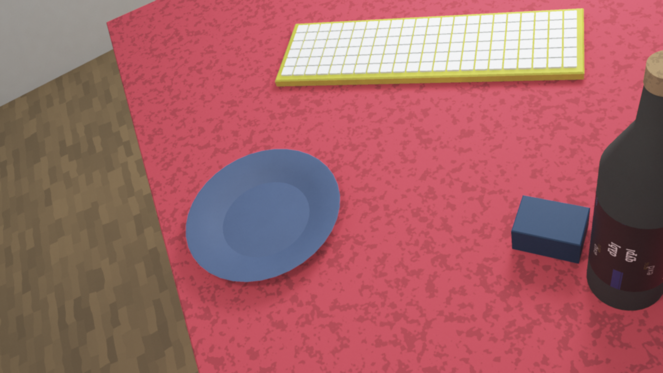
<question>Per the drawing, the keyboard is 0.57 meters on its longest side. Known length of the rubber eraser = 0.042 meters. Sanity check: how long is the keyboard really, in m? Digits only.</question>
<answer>0.57</answer>
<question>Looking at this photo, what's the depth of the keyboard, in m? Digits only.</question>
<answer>1.256</answer>
